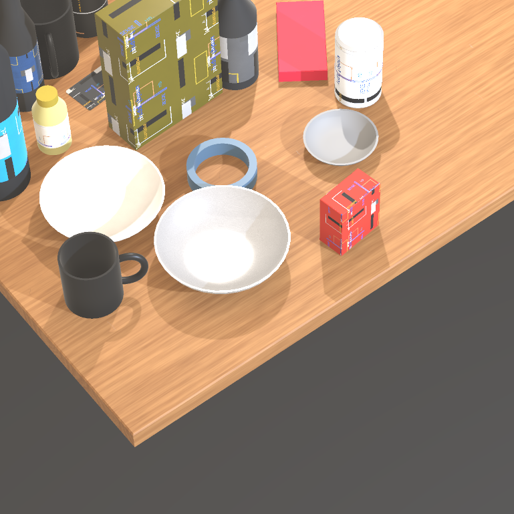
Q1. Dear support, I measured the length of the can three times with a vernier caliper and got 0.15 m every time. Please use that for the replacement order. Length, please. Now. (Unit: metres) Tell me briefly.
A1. 0.15 m end to end.

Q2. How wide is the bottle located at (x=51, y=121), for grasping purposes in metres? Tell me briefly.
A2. 0.06 m wide.

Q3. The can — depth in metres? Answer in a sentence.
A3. The depth is 2.93 m.

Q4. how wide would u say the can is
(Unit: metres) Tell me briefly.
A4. 0.07 m wide.

